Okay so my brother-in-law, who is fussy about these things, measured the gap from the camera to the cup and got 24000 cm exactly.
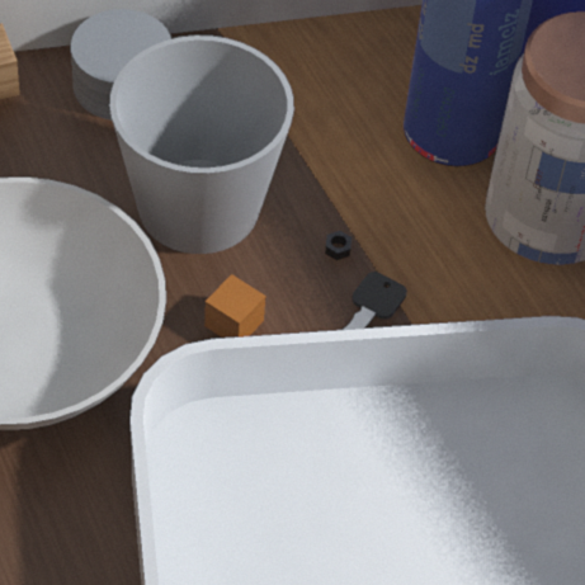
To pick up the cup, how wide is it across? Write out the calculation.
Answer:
24000 cm can't be right, so I'll go by the picture.
Distance from the camera ≈ 94.1 cm
Endpoints: (112, 112), (273, 169)
Apparent size = sqrt((273 - 112)^2 + (169 - 112)^2) = 171 px
Focal length ≈ 1930 px
Physical size = distance from the camera * apparent size / focal length = 94.1 * 171 / 1930 = 8.3 cm
